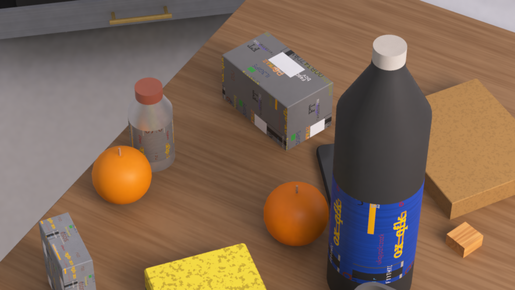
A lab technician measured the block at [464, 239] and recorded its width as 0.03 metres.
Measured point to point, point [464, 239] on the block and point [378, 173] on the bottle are 0.22 metres apart.
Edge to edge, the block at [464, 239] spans 0.03 metres.
